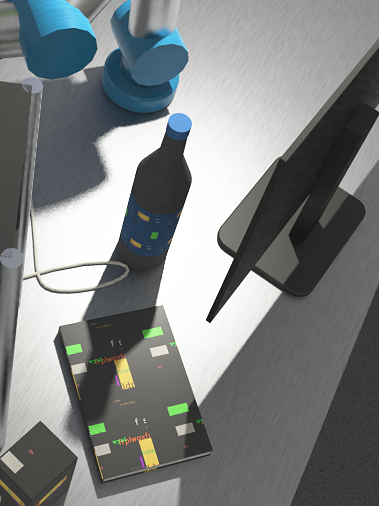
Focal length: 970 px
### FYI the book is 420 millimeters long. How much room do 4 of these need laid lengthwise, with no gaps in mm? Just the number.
1680

